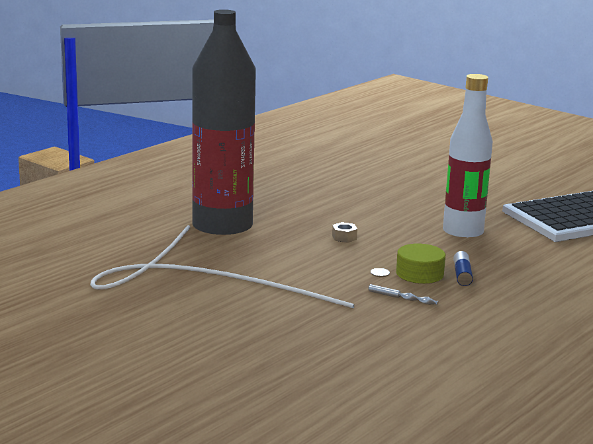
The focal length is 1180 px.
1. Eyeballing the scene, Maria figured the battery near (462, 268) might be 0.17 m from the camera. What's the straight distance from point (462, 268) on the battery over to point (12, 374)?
About 0.6 m.
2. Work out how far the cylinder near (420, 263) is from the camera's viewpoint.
About 1.54 m.
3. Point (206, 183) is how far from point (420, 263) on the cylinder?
About 0.33 m.
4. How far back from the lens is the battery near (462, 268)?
About 1.55 m.
